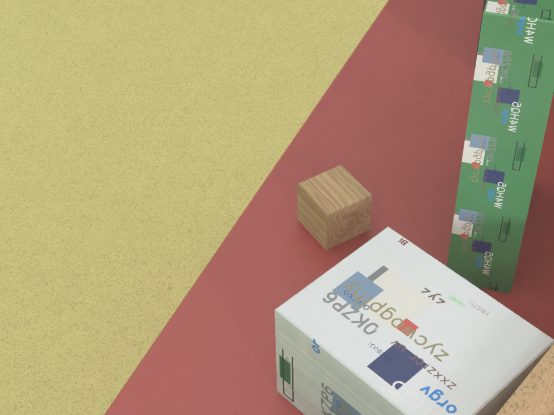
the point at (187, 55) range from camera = 180 cm
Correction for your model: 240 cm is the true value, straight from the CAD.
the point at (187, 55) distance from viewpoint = 240 cm
